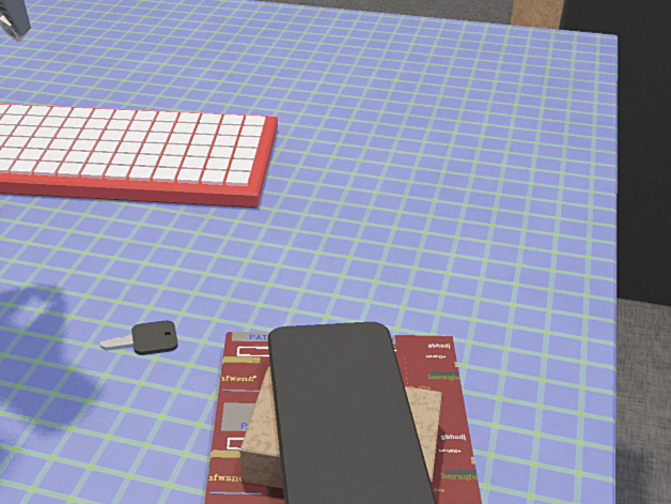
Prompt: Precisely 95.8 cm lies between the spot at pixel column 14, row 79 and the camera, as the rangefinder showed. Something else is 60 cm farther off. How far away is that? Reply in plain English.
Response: That would be 155.8 cm.

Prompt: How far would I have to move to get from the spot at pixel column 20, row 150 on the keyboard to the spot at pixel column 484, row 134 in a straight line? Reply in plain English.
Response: I get 41.7 cm.

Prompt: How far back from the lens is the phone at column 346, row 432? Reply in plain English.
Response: 49.3 cm from the camera.

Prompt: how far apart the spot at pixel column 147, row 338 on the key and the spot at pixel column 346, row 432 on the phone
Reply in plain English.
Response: 18.9 cm

